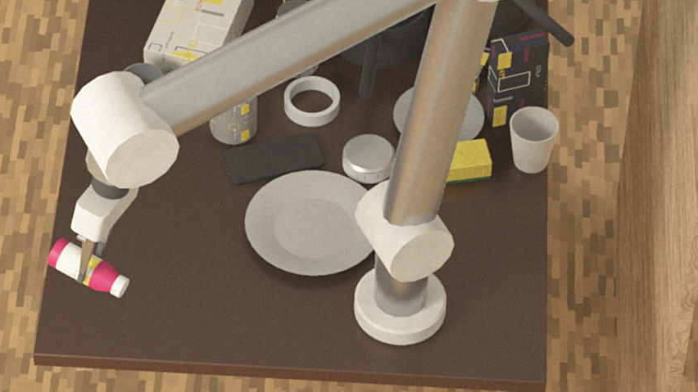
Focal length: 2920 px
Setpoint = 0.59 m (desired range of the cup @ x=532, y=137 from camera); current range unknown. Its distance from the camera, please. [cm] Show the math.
Actual size ~ 6.9 cm
Opposite edges: (511, 133), (552, 145)
Apparent size = sqrt((552 - 511)**2 + (145 - 133)**2) = 43 px
Distance = focal length * actual size / apparent size = 2920 * 6.9 / 43 = 468.6 cm
